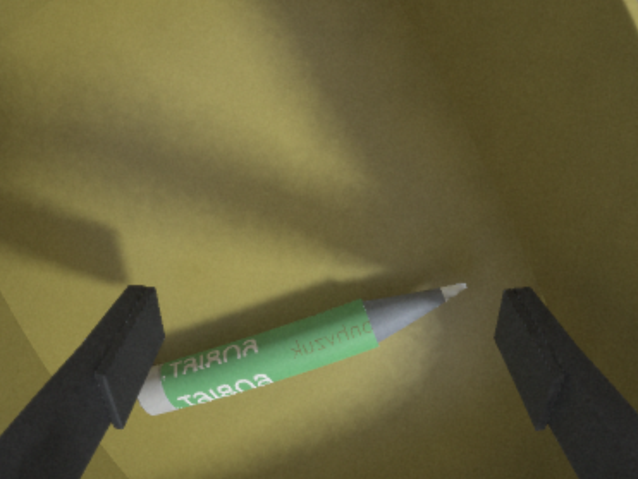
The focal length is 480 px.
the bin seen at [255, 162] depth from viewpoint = 13.4 cm
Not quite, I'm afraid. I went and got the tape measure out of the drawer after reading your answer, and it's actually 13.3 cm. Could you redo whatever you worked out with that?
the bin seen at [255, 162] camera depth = 13.3 cm
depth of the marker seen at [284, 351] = 12.9 cm
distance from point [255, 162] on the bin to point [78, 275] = 6.7 cm
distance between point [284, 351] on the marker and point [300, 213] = 3.9 cm
